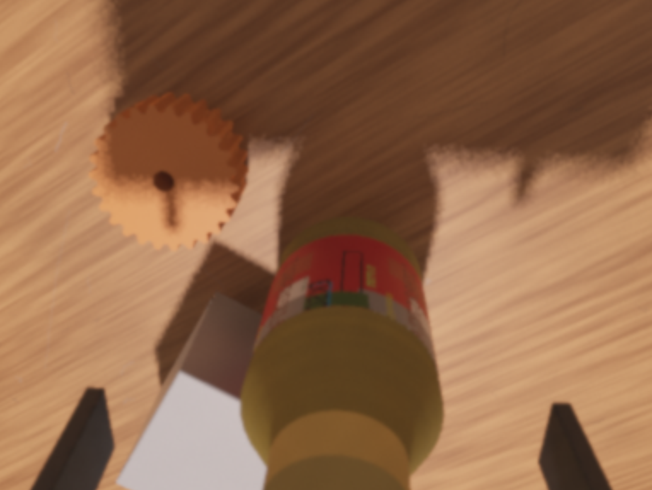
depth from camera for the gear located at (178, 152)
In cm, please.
18cm
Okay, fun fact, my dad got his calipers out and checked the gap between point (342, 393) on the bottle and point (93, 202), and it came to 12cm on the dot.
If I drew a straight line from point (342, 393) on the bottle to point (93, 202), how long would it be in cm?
12cm
